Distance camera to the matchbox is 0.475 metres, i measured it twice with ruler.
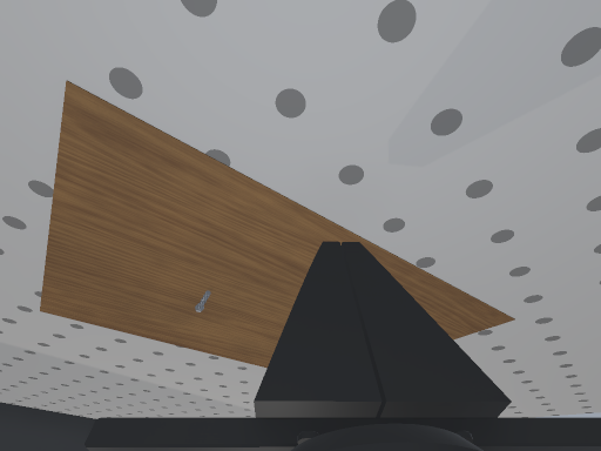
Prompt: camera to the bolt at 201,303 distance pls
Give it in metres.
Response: ~0.24 metres

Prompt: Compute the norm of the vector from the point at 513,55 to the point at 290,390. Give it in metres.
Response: ~0.126 metres

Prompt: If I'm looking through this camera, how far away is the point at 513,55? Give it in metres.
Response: ~0.104 metres

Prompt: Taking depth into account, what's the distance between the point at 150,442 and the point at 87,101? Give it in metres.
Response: ~0.123 metres

